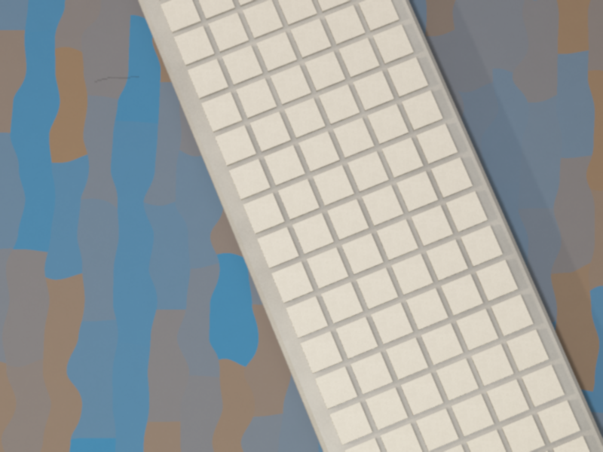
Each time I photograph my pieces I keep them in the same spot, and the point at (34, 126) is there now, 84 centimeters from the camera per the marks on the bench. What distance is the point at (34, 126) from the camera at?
84 centimeters

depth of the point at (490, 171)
roughly 84 centimeters

